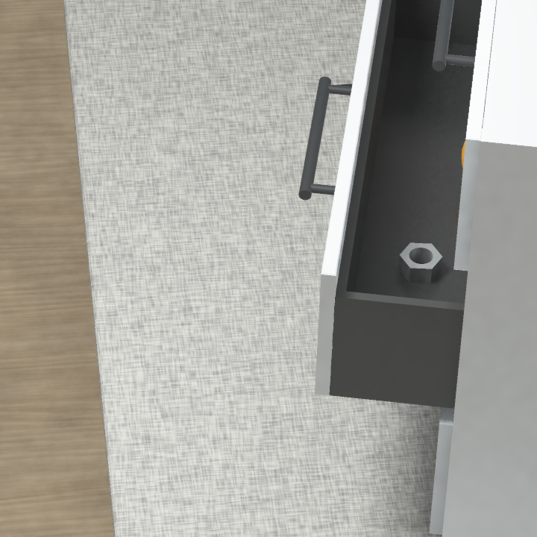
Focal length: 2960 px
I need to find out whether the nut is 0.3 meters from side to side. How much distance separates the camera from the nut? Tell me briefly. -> About 2.55 meters.
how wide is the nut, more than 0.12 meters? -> No.
